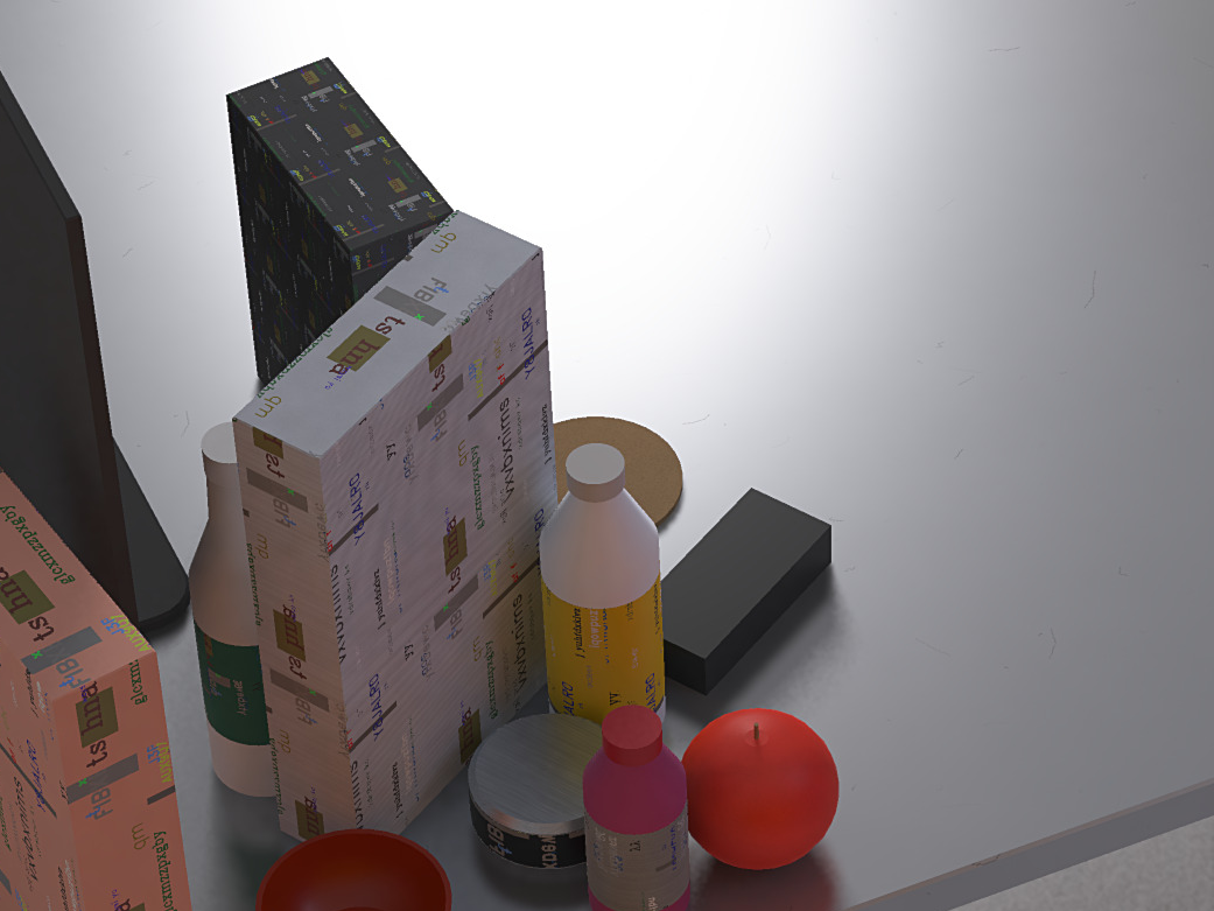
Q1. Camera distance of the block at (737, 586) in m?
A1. 2.77 meters

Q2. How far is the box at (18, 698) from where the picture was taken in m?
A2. 2.42 meters

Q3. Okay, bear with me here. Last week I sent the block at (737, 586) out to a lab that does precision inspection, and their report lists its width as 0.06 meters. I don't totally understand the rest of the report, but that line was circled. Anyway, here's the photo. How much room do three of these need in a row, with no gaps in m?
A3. 0.18 meters

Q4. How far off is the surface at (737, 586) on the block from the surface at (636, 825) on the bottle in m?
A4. 0.23 meters

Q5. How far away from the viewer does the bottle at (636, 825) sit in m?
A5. 2.59 meters

